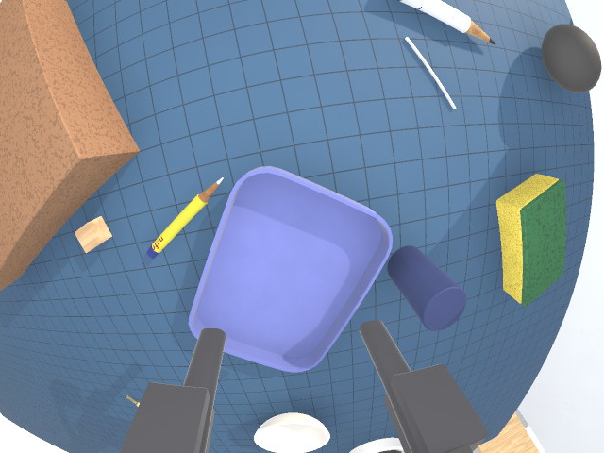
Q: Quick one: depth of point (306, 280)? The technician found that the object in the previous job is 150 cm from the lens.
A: 19.7 cm
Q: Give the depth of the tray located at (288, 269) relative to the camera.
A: 19.4 cm
